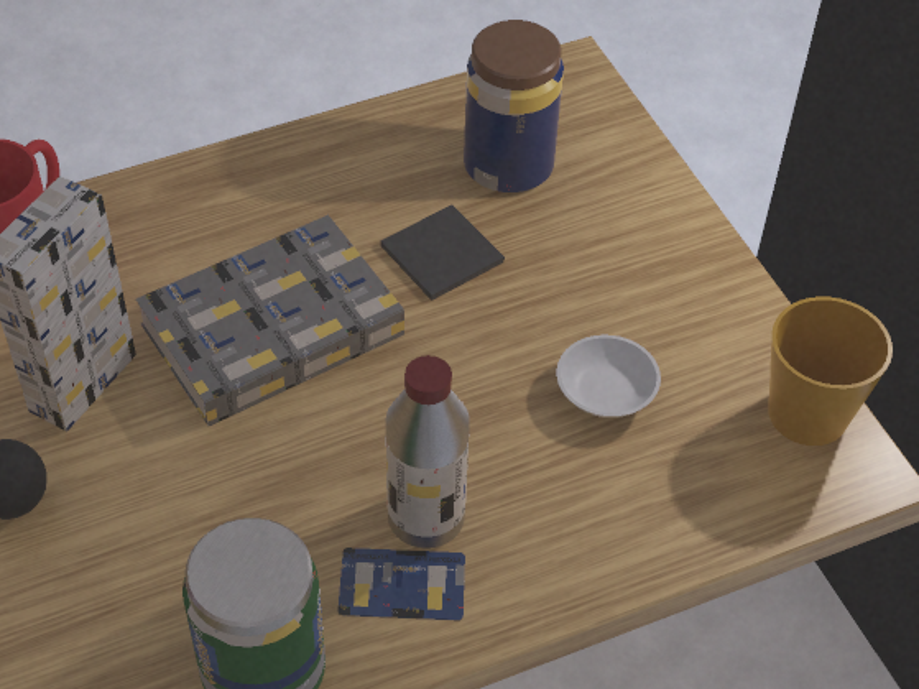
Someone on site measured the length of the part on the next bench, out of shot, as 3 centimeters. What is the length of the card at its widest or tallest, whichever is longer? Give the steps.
Depth ~ 111.3 cm
Opposite edges: (341, 581), (463, 586)
Span in pixels = sqrt((463 - 341)**2 + (586 - 581)**2) = 122 px
Focal length ~ 1600 px
Real span = depth * span in pixels / focal length = 111.3 * 122 / 1600 = 8.5 cm
